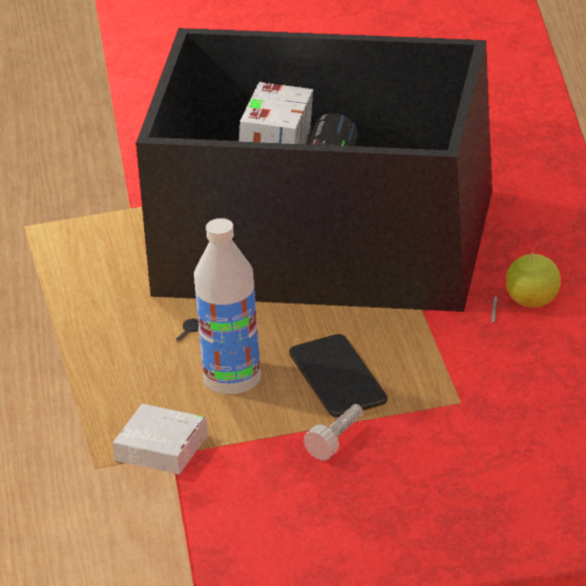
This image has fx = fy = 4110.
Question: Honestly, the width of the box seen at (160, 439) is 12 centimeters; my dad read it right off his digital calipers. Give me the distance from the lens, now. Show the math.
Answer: Actual size = 12.0 cm (given)
Endpoints: (121, 430), (198, 447)
Apparent size = sqrt((198 - 121)**2 + (447 - 430)**2) = 79 px
Distance from the camera = focal length * actual size / apparent size = 4110 * 12.0 / 79 = 624.3 cm
